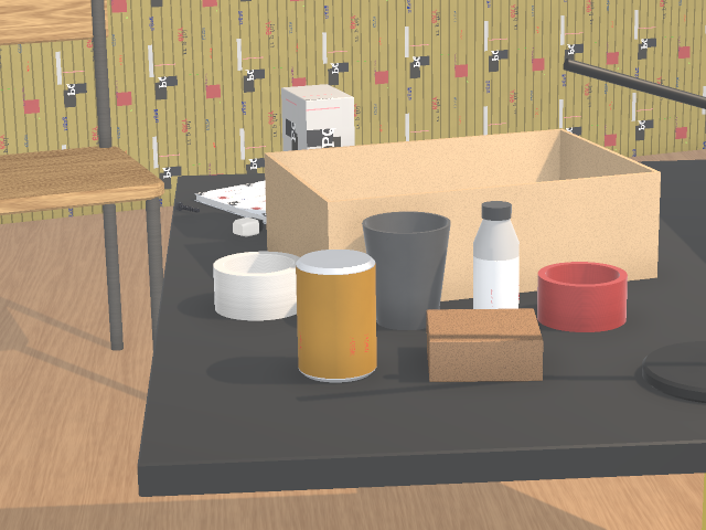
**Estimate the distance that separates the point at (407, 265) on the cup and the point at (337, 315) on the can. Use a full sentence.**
A straight line from the point at (407, 265) on the cup to the point at (337, 315) on the can would be 0.16 m long.

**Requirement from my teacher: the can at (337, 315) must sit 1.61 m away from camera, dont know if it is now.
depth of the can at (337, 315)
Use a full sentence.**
The distance from the camera to the can at (337, 315) is 1.54 m.

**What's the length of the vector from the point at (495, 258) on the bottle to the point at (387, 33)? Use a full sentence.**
The Euclidean distance from the point at (495, 258) on the bottle to the point at (387, 33) measures 3.57 m.

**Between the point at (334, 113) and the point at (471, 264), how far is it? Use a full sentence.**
A string stretched from the point at (471, 264) to the point at (334, 113) would measure 0.3 m.

